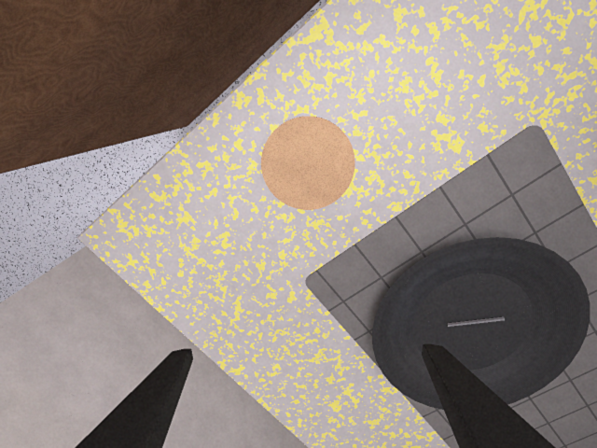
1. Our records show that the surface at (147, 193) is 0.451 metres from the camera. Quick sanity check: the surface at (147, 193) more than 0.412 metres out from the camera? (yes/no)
yes
